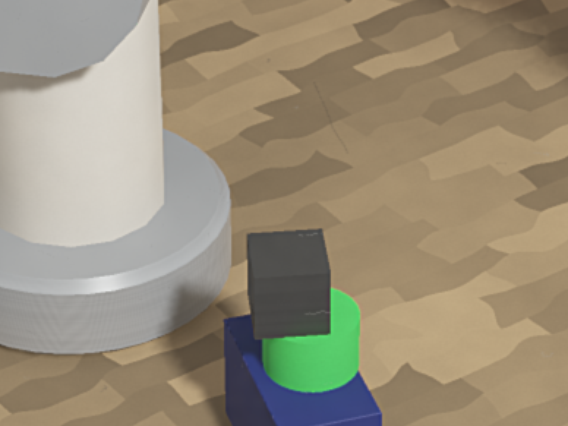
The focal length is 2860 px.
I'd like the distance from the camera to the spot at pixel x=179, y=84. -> Approx. 121.2 cm.
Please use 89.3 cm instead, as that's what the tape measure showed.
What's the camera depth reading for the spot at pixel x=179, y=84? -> 89.3 cm.
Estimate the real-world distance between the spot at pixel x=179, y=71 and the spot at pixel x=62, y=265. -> Approx. 14.4 cm.
